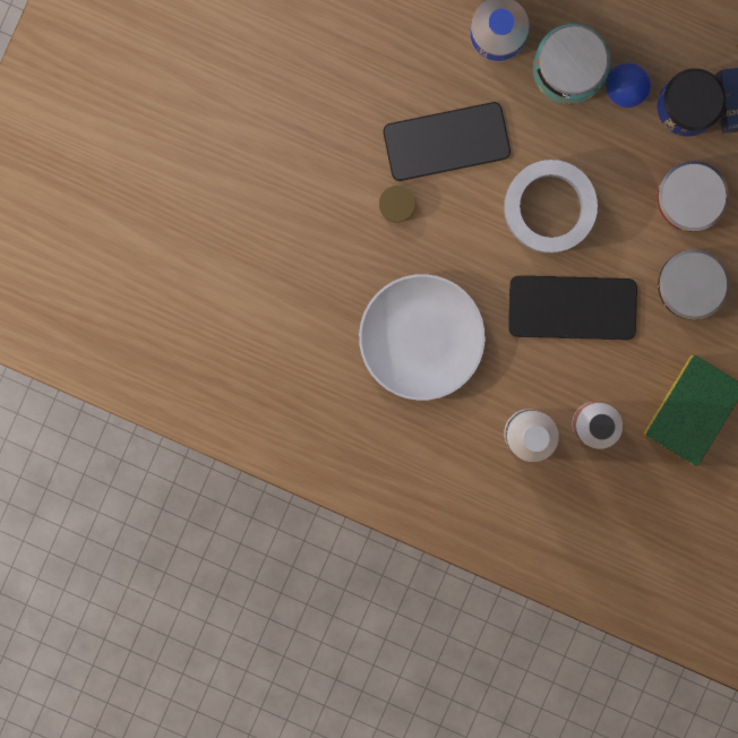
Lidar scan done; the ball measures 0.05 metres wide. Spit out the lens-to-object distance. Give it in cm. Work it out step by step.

Physical span ≈ 5.0 cm (as stated)
Opposite edges: (612, 101), (643, 69)
Apparent span = √((643 − 612)² + (101 − 69)²) = 45 px
Focal length ≈ 3170 px
Distance = focal length × physical span ÷ apparent span = 3170 × 5.0 ÷ 45 = 352.2 cm
